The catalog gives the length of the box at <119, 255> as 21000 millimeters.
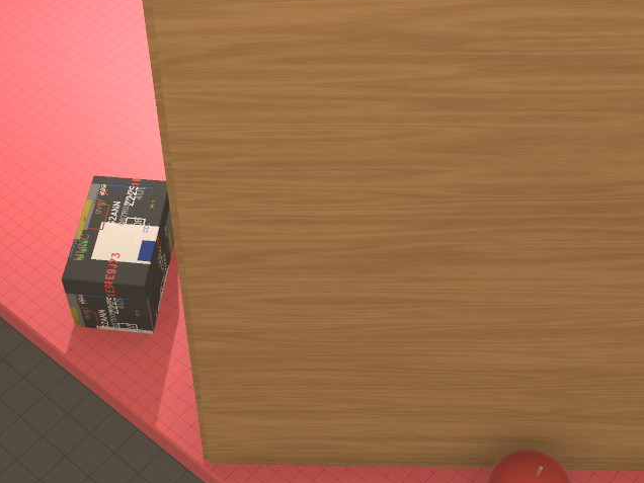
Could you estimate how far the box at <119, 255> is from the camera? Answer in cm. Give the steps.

21000 millimeters can't be right, so I'll go by the picture.
True size ≈ 14.1 cm
Edge pixels: (102, 328), (137, 179)
Size in the image = √((137 − 102)² + (328 − 179)²) = 153 px
Focal length ≈ 940 px
Depth = focal length × true size / size in the image = 940 × 14.1 / 153 = 86.6 cm
